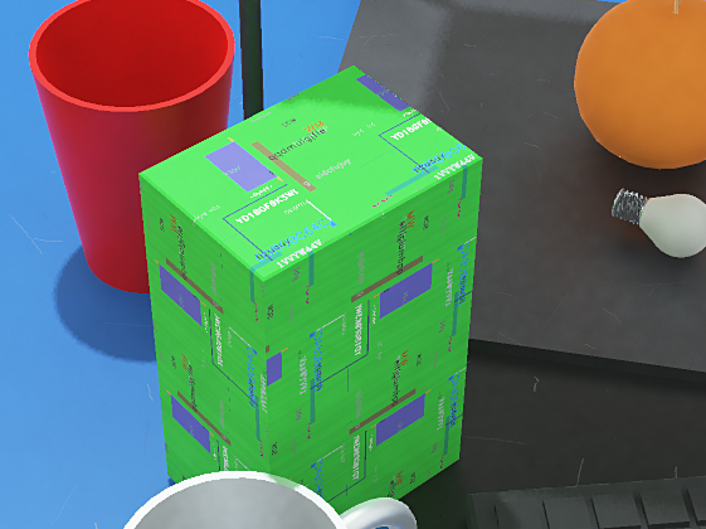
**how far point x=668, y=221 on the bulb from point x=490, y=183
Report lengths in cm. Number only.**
9.4

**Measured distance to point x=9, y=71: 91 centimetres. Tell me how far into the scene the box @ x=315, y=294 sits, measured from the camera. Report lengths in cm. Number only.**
59

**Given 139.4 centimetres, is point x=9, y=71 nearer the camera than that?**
yep

